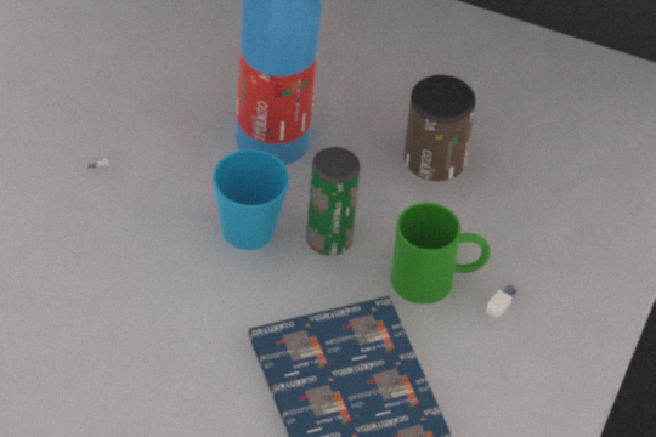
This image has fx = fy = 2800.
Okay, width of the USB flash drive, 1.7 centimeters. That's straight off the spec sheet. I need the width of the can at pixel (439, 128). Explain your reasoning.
Depth ≈ 319.7 cm
Endpoints: (407, 123), (470, 132)
Size in pixels = √((470 − 407)² + (132 − 123)²) = 64 px
Real size = depth × size in pixels ÷ focal length = 319.7 × 64 ÷ 2800 = 7.3 cm
